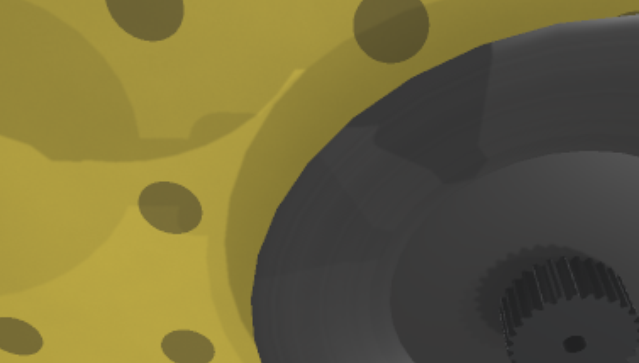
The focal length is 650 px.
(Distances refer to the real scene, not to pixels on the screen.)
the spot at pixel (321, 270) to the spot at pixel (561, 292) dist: 6.5 centimetres
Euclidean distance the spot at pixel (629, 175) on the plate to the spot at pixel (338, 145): 7.7 centimetres
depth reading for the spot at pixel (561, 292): 16.5 centimetres
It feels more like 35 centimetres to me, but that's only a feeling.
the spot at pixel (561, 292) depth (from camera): 16.5 centimetres
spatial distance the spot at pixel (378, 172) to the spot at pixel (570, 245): 6.2 centimetres
